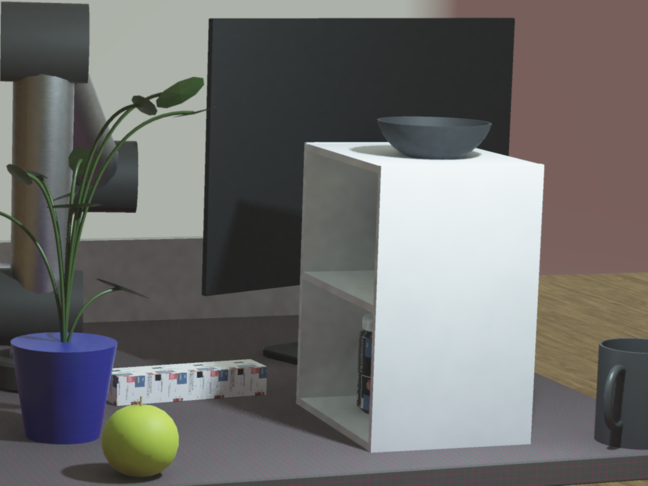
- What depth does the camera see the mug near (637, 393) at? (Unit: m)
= 2.33
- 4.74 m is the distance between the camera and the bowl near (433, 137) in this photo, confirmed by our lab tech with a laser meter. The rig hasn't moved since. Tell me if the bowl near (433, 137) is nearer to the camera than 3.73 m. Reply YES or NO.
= NO.
